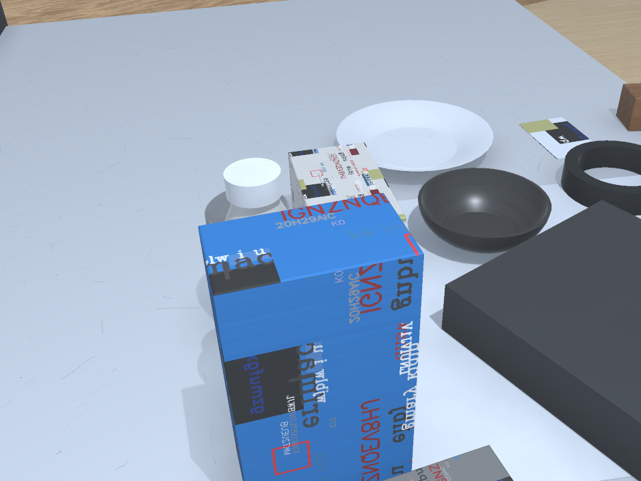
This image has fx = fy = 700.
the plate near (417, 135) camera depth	76.5 cm
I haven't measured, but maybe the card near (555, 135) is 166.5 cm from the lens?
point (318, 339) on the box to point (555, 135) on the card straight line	53 cm
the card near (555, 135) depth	75.8 cm
